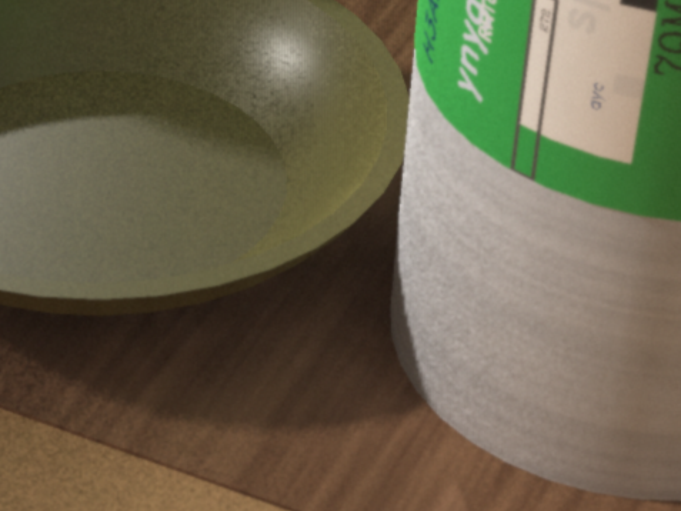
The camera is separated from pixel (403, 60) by 346mm.
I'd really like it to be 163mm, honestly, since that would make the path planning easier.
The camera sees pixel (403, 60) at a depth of 346mm.
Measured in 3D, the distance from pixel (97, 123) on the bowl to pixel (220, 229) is 28mm.
